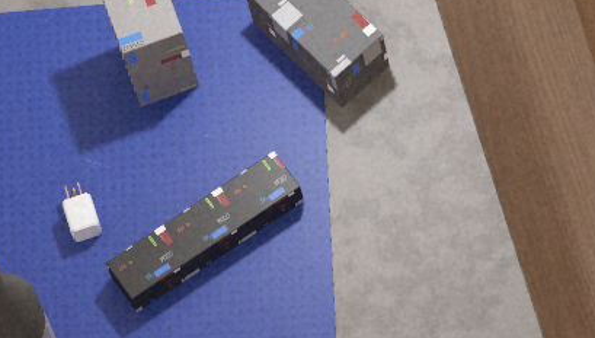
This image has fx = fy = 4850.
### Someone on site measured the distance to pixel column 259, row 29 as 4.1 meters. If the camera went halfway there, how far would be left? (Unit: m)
2.05

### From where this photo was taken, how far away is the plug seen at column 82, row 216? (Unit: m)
4.02

